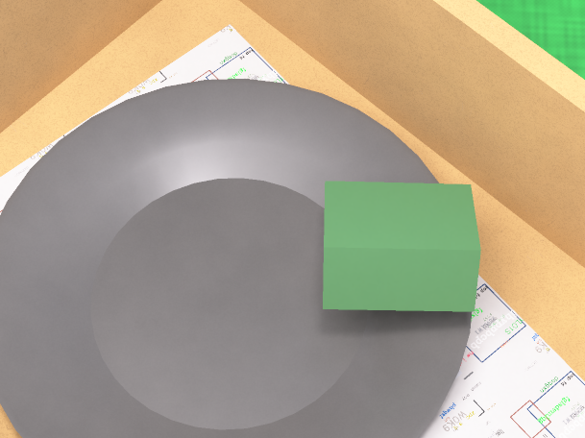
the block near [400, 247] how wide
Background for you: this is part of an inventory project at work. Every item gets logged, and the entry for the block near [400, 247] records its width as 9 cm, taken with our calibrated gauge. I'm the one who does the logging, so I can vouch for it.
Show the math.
Real span: about 9.0 cm (as stated)
No estimate is needed, so the answer is 9.0 cm.
